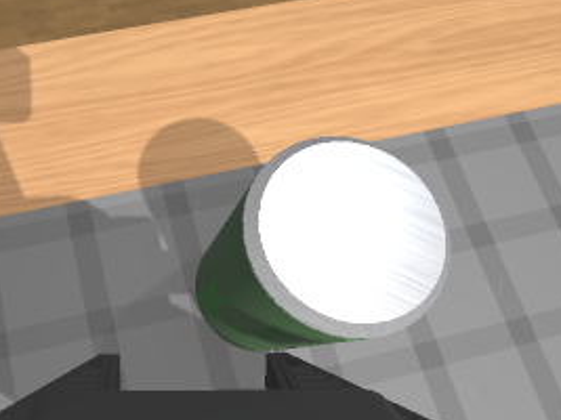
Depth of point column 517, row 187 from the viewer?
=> 34.1 centimeters
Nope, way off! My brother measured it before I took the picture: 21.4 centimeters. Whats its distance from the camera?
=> 21.4 centimeters
